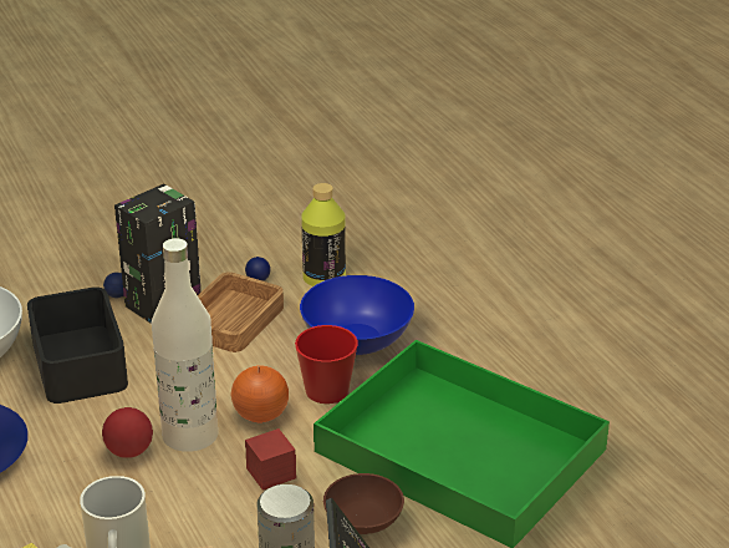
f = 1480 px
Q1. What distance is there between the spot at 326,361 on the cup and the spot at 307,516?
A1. 0.35 meters

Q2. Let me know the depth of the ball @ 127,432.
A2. 1.92 meters

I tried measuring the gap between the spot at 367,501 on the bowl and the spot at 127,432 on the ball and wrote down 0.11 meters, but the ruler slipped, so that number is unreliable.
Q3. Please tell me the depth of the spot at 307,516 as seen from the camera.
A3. 1.7 meters

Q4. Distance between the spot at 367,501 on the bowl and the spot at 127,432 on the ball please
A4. 0.33 meters

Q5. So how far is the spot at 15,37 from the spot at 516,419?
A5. 1.57 meters

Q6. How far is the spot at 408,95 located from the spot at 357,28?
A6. 0.33 meters

